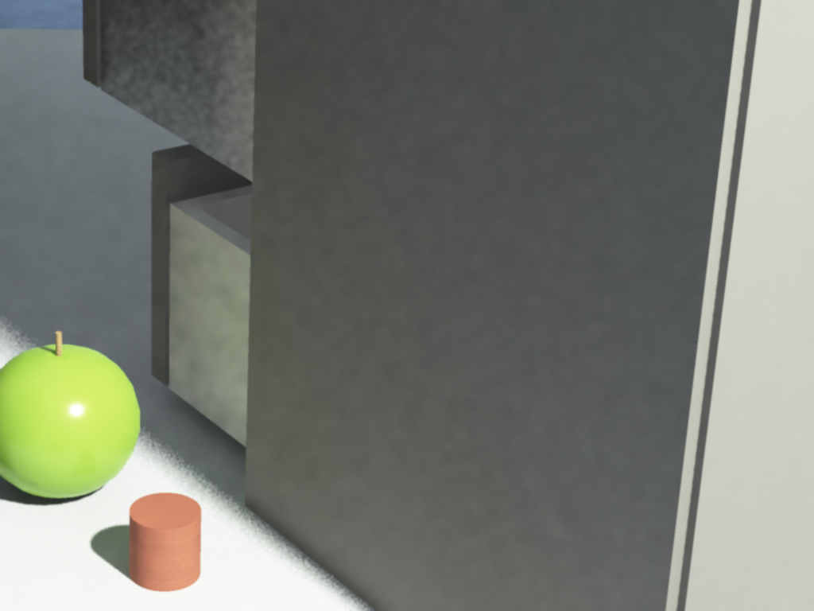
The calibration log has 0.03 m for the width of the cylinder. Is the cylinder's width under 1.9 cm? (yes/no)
no

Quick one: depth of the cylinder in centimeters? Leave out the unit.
91.6

